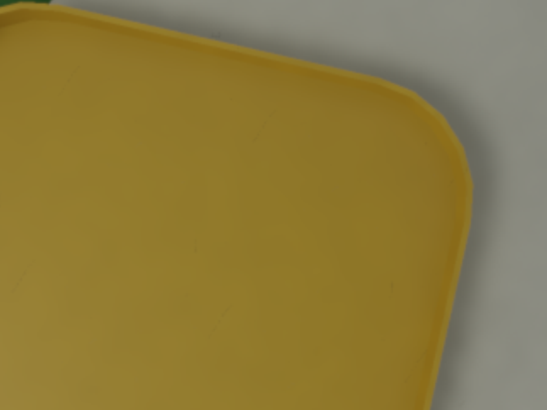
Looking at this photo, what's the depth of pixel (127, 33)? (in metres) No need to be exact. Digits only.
0.4
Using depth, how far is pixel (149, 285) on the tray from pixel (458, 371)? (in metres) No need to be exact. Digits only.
0.14
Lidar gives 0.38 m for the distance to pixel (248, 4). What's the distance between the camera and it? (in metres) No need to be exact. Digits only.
0.38
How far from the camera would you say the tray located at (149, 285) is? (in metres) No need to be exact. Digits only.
0.37
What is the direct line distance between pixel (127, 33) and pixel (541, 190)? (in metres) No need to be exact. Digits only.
0.19
